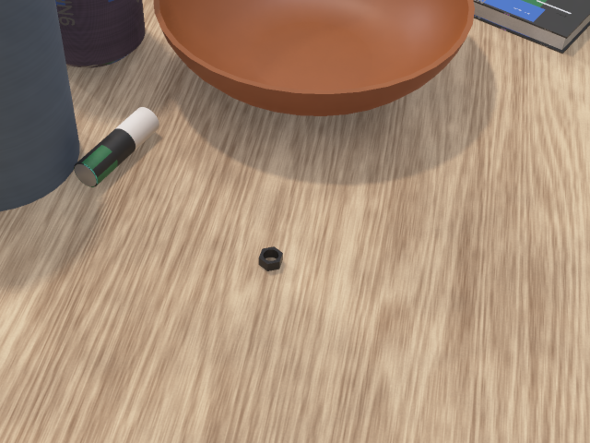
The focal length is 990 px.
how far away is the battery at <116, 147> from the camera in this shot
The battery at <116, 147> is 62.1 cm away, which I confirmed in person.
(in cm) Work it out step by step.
Depth ≈ 62.1 cm (given)
Answer: 62.1 cm
